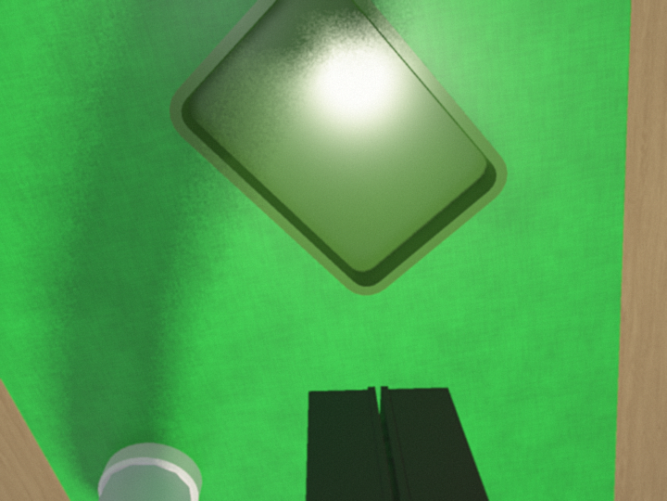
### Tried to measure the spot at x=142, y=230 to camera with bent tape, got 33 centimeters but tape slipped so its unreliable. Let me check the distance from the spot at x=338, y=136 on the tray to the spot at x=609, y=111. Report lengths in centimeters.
19

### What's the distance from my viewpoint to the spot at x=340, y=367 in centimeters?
46.3

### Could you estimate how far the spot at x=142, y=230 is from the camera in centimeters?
40.4

